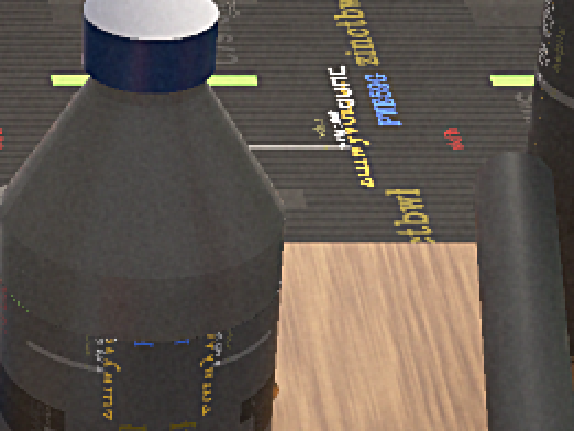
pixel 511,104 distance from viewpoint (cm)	244.4
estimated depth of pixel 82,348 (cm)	63.8
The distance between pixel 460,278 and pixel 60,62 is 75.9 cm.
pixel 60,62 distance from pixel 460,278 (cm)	75.9
